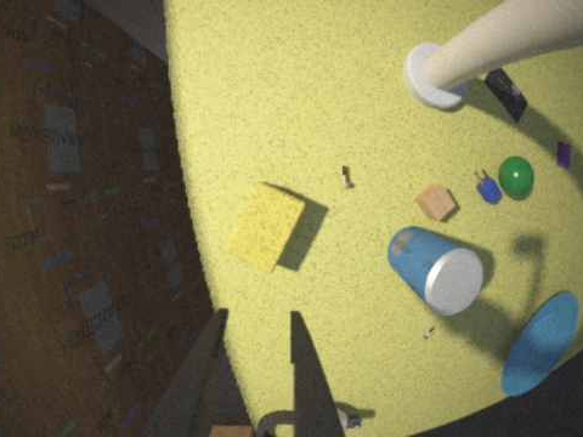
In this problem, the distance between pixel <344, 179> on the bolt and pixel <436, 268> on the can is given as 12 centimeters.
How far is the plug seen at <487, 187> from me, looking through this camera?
23.7 centimeters
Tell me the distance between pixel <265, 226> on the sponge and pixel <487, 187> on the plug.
23.1 centimeters
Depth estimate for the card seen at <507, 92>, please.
23.9 centimeters
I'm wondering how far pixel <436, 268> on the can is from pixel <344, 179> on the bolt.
12 centimeters
